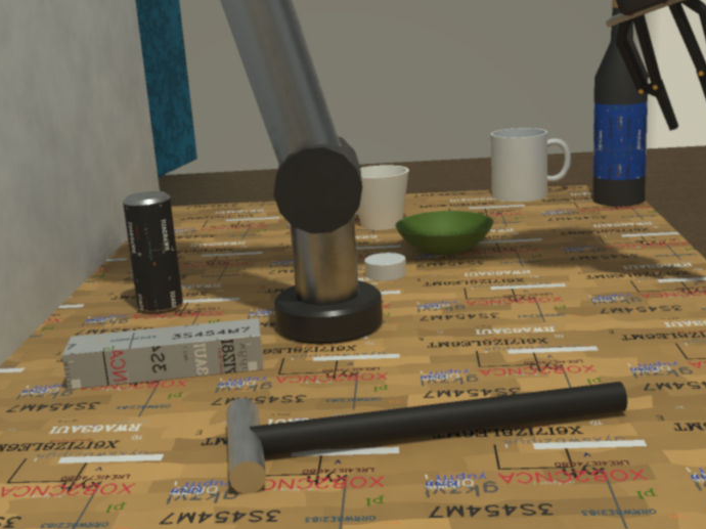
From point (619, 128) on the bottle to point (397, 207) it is 13in.
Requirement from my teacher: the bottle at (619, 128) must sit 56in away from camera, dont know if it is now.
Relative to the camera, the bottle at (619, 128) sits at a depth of 54in.
